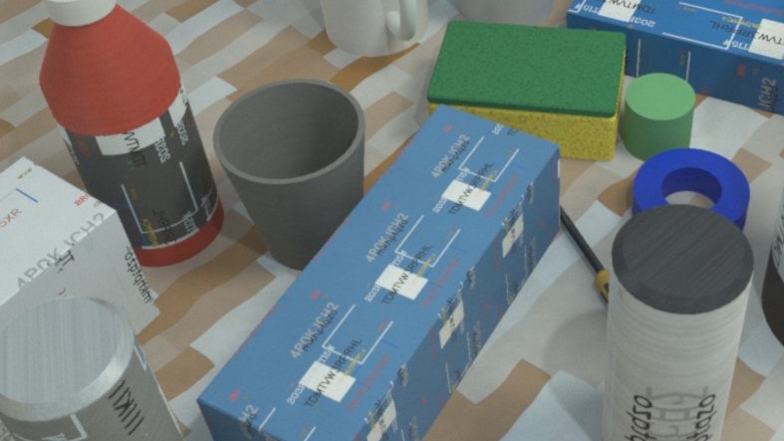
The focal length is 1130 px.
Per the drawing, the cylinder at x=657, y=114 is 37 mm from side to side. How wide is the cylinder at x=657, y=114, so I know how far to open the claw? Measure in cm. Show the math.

True span = 3.7 cm (as stated)
No estimate is needed, so the answer is 3.7 cm.
